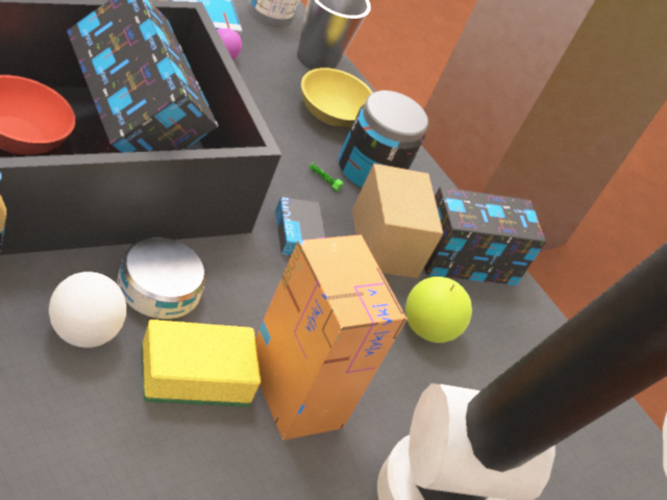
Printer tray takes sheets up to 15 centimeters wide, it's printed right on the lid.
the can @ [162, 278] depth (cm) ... 100
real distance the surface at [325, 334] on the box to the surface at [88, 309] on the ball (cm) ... 22
